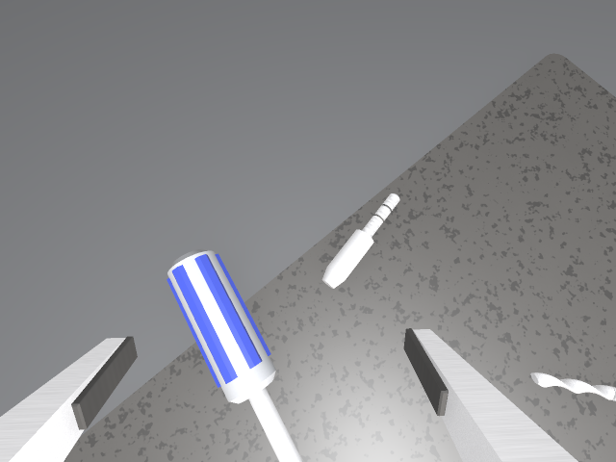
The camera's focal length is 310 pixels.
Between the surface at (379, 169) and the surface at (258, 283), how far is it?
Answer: about 9.8 cm
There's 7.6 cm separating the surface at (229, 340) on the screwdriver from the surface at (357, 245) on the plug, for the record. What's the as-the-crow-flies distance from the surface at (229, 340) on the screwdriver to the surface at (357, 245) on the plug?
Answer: 7.6 cm
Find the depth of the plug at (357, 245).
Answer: about 15.8 cm
